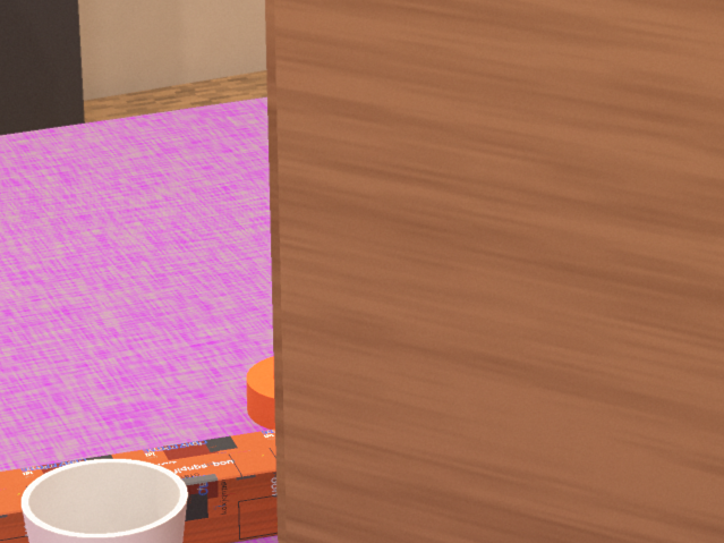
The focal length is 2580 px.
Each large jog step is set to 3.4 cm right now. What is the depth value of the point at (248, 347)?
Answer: 145 cm
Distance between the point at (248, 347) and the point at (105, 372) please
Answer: 8.3 cm
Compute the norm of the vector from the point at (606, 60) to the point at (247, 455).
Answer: 37.8 cm
